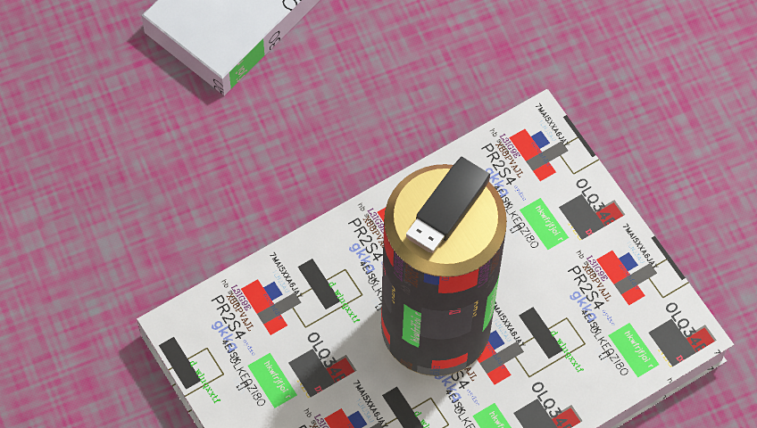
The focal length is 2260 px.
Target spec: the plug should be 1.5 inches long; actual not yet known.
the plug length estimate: 1.7 inches
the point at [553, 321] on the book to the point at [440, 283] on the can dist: 5.5 inches
